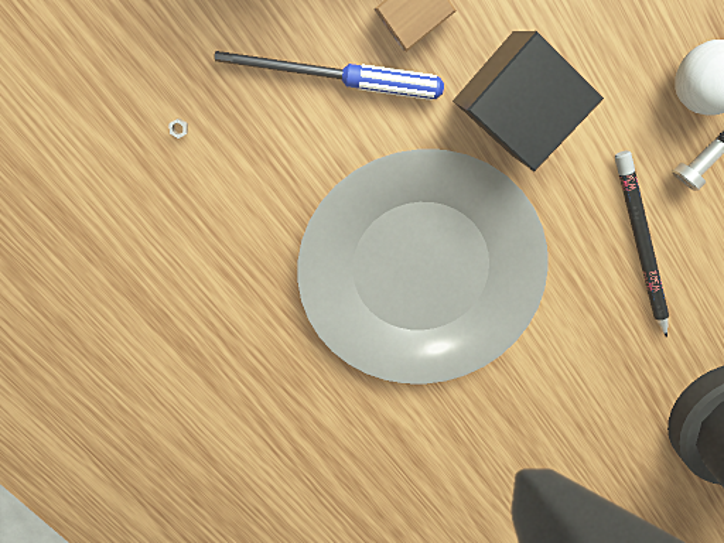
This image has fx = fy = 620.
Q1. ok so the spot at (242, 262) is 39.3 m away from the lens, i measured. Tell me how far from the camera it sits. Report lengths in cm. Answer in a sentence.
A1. I think there's been a mix-up: it looks like 39.3 cm, not 39.3 m.

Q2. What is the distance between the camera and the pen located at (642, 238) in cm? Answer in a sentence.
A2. Its depth is about 38.4 cm.

